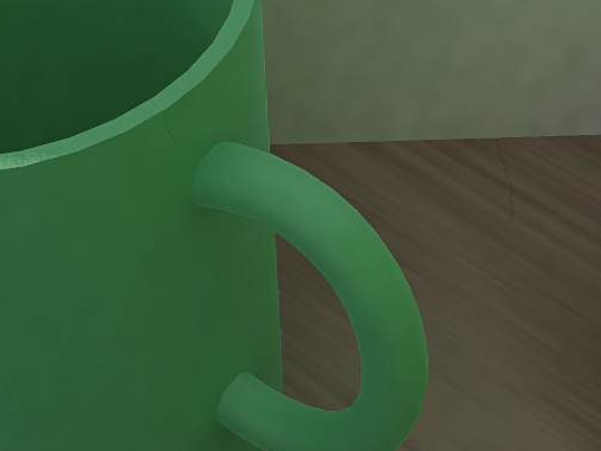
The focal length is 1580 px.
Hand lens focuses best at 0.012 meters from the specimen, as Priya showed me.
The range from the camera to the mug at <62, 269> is 0.223 meters.
